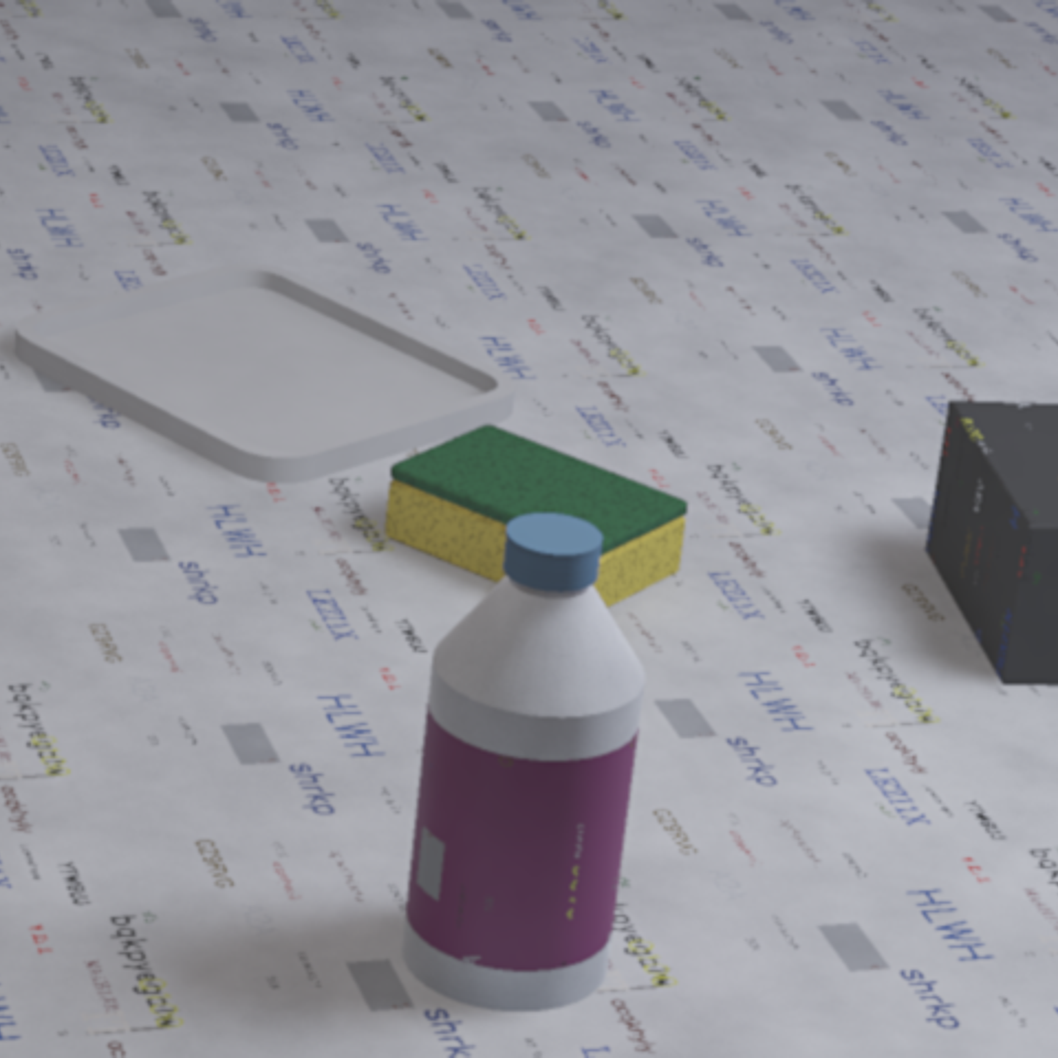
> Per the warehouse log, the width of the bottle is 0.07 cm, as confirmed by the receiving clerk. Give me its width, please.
Roughly 0.07 m. The 0.07 cm figure must have the wrong number or unit.
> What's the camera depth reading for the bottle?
About 1.27 m
